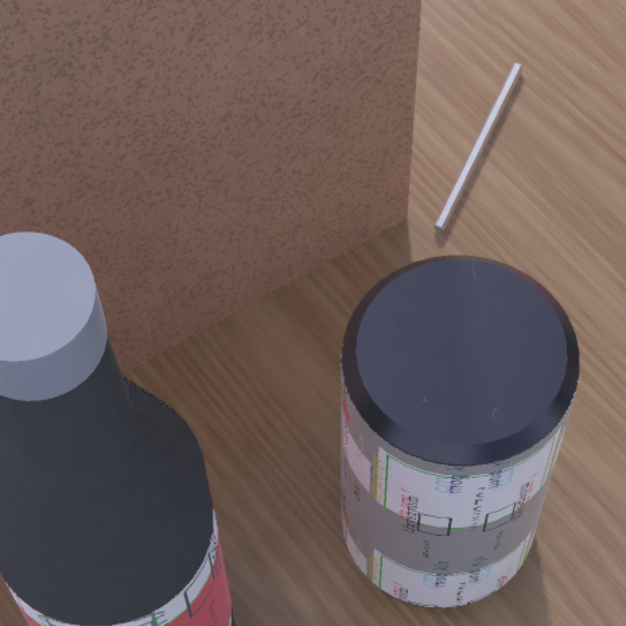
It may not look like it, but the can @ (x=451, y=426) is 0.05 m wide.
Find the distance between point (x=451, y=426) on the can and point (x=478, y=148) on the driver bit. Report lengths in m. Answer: About 0.169 m
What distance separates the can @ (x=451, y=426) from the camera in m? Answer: About 0.339 m
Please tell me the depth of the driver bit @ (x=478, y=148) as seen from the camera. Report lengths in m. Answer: About 0.48 m
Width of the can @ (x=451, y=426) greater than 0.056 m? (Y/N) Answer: N
